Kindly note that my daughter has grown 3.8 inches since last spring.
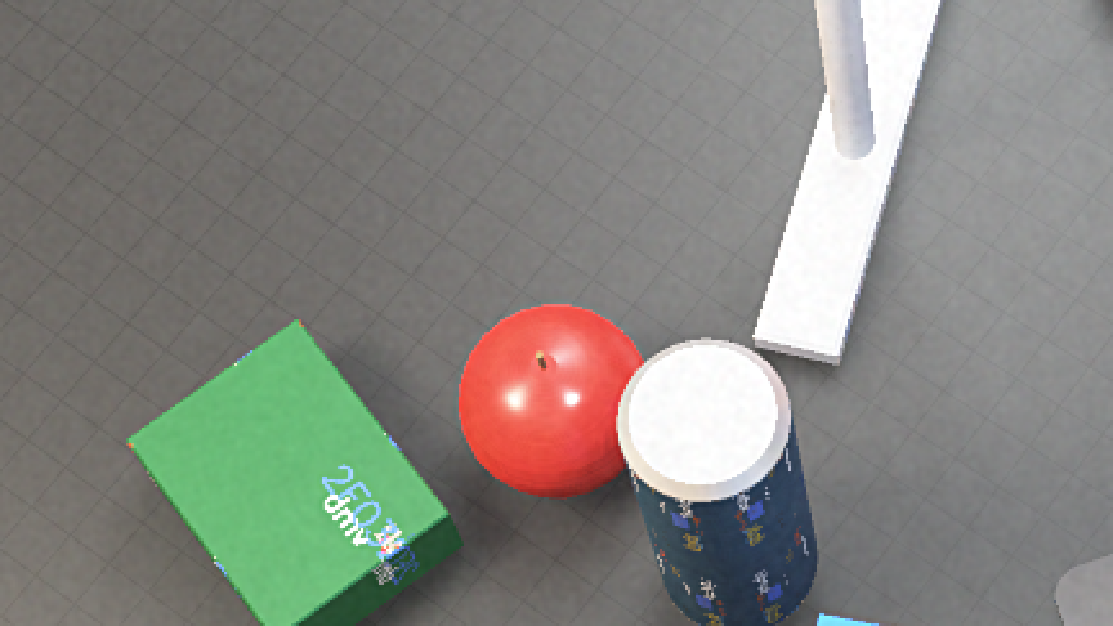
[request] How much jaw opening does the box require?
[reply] 2.8 inches.
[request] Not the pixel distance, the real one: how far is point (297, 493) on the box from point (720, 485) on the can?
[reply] 7.3 inches.
